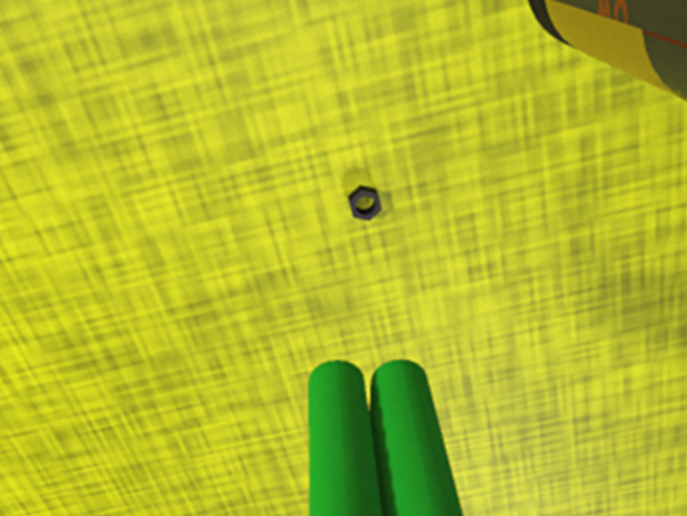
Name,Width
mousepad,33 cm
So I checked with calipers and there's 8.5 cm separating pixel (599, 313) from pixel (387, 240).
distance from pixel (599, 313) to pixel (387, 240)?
8.5 cm.
